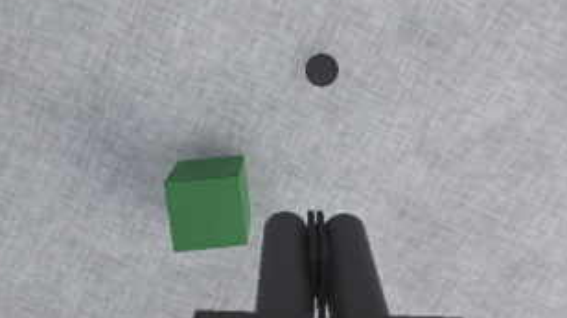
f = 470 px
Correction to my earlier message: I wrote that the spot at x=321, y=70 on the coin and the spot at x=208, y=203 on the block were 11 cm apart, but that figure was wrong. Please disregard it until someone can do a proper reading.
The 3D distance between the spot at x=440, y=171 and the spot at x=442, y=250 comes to 5 cm.
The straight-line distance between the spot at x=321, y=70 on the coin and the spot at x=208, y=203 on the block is 9.3 cm.
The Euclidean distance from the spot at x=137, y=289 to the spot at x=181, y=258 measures 3.3 cm.
